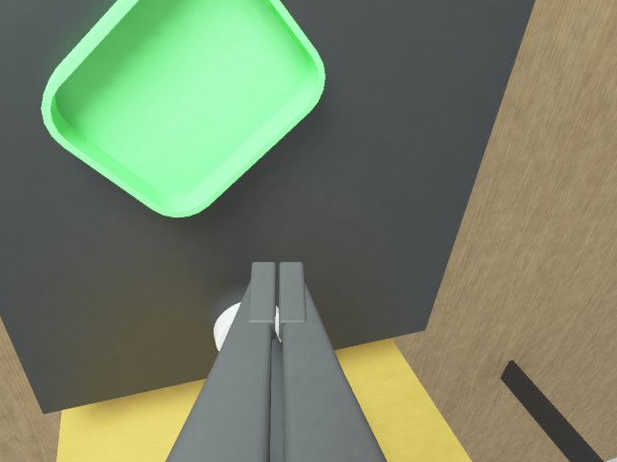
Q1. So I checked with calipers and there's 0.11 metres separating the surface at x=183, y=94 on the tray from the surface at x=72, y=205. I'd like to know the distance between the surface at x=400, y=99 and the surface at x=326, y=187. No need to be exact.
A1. approx. 0.09 metres

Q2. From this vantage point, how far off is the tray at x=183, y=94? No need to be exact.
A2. approx. 0.28 metres

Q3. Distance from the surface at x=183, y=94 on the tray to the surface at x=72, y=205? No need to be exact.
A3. 0.11 metres

